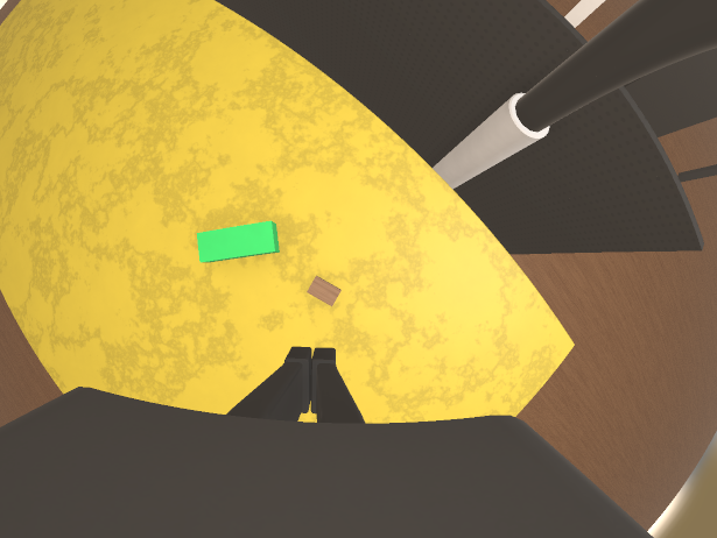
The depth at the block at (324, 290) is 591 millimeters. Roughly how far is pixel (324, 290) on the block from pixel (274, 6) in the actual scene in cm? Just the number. 133.4
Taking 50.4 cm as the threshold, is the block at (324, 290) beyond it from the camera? Yes
